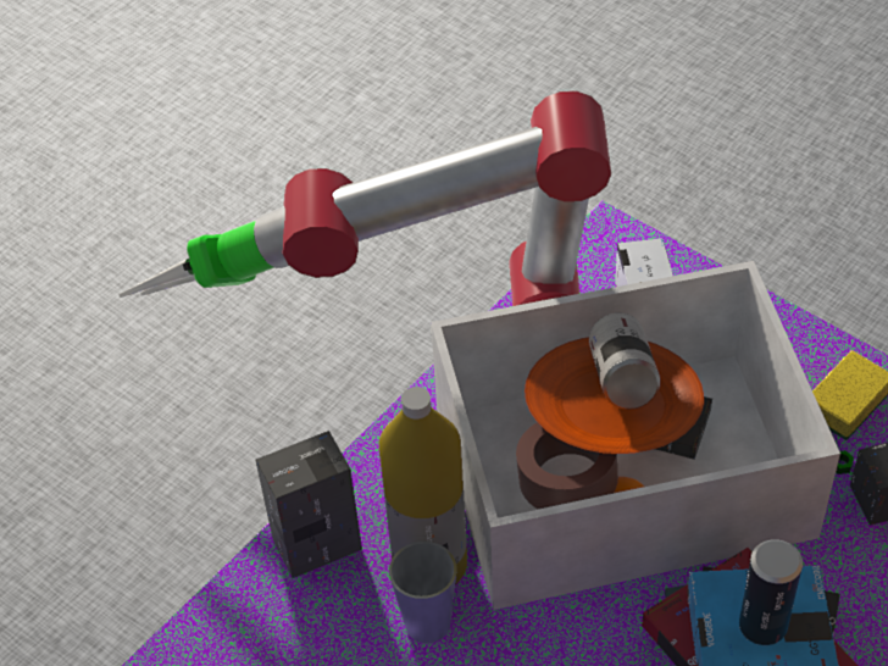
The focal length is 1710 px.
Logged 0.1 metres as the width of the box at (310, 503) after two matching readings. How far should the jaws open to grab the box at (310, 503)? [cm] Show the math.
True size ≈ 10.0 cm (your figure)
No estimate is needed, so the answer is 10.0 cm.
